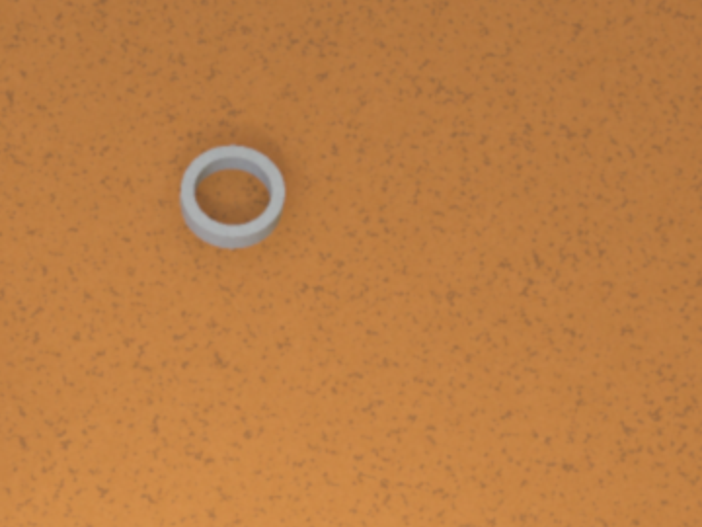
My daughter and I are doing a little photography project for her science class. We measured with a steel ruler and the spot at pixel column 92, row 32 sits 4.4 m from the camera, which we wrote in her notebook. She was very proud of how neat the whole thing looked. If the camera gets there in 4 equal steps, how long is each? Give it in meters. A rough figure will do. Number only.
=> 1.1
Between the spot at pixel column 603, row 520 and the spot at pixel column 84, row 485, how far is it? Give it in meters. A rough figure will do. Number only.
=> 0.5
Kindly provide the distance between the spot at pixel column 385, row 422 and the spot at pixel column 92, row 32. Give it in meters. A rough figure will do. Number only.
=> 0.5
